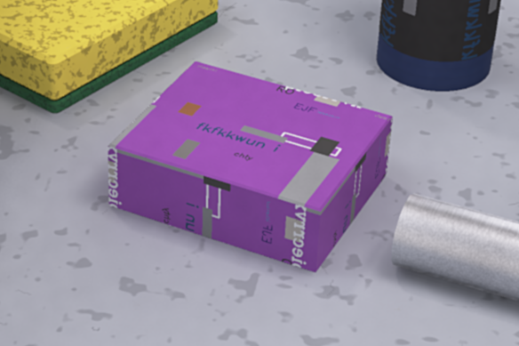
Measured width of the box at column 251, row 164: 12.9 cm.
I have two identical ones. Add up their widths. 25.8 cm
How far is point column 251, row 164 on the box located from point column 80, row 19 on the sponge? 17.7 cm
